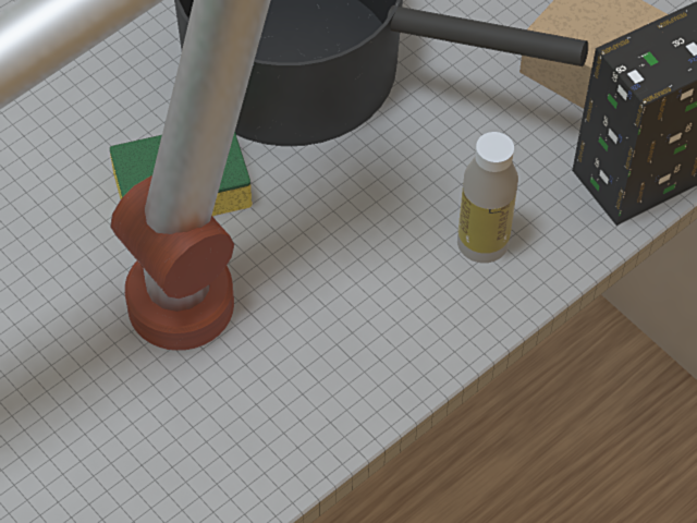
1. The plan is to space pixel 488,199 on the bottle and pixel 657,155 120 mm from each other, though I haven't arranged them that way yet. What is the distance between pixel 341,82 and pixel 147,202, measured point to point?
238 mm
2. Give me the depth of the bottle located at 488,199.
1453 mm
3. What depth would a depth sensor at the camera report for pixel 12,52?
1127 mm
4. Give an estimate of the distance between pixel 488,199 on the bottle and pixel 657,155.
152 mm
